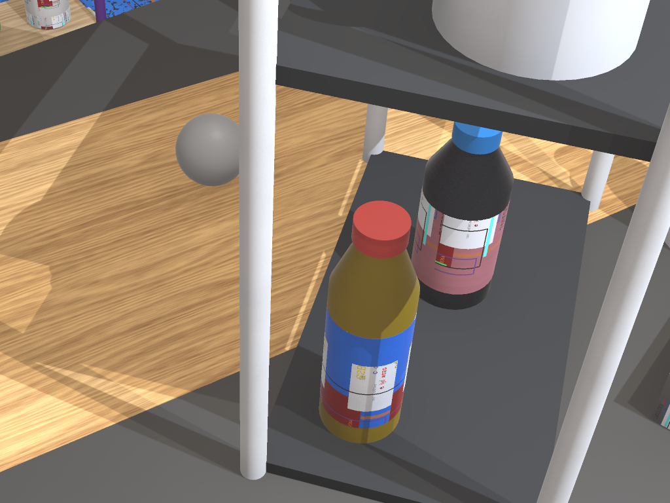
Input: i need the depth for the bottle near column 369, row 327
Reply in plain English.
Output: It's roughly 58.9 cm from the lens.
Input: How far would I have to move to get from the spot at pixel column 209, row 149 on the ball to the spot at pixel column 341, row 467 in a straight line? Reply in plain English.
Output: 26.6 cm or so.
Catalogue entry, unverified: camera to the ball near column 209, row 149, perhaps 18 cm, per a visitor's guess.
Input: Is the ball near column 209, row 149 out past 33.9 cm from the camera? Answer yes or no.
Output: Yes.
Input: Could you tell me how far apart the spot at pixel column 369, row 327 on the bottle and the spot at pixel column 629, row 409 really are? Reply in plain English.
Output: 21.4 cm
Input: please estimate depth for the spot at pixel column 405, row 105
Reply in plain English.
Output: About 44.9 cm.
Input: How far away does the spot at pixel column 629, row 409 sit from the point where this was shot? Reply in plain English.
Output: It's 70.5 cm away.
